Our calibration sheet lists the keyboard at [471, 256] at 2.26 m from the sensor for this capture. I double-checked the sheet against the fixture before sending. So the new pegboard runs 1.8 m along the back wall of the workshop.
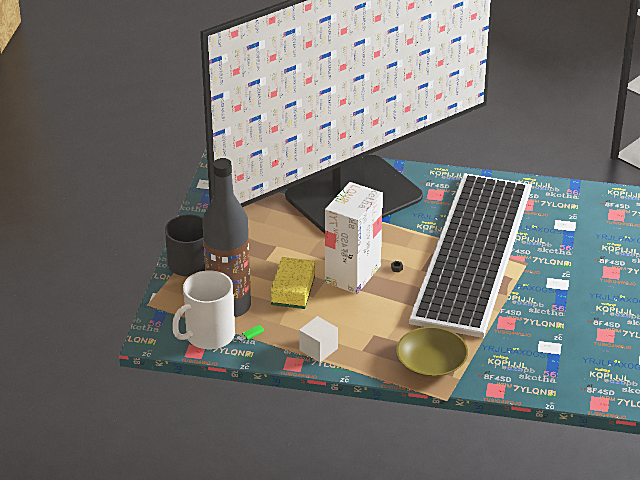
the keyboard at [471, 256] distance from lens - 2.26 m
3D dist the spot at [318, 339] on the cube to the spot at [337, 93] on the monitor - 0.35 m
